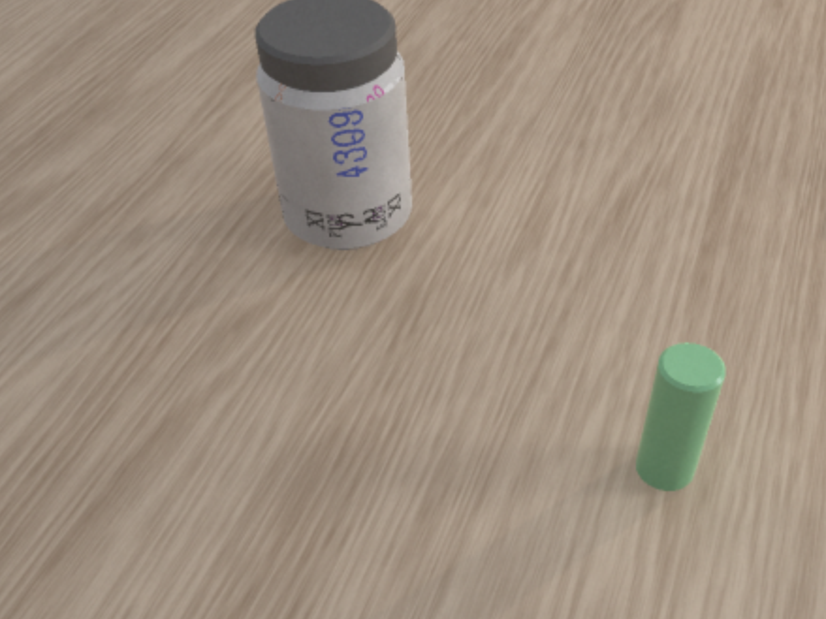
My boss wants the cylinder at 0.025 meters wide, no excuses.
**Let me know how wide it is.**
0.02 meters

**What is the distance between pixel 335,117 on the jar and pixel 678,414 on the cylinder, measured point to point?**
0.178 meters

